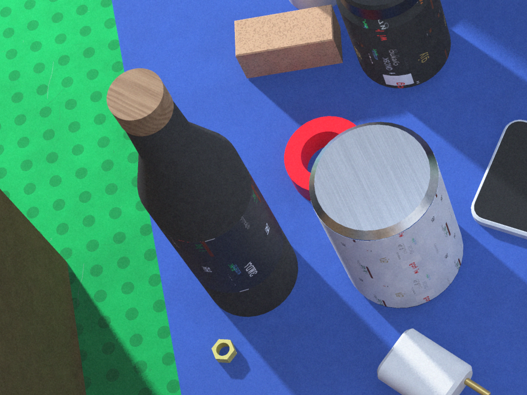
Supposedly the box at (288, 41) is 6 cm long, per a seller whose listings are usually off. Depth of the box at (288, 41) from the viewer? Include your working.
True size: about 7.0 cm
Edges: (235, 50), (340, 33)
Size in the image = sqrt((340 - 235)^2 + (50 - 33)^2) = 106 px
Focal length: about 1550 px
Distance = focal length * true size / size in the image = 1550 * 7.0 / 106 = 102.4 cm
